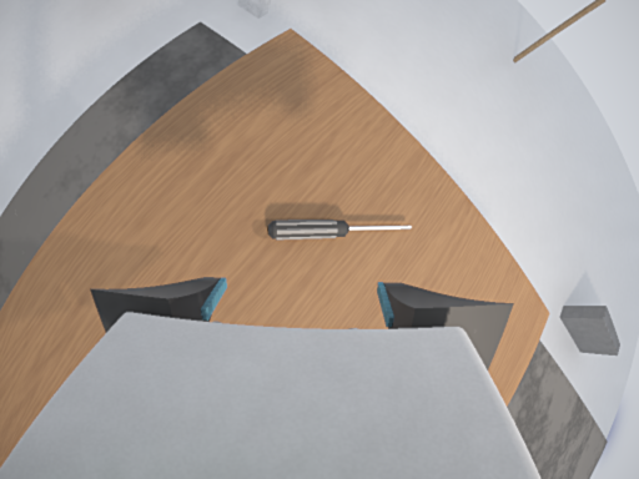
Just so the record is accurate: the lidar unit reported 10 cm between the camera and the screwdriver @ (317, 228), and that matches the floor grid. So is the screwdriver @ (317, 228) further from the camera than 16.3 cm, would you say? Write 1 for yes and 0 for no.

0

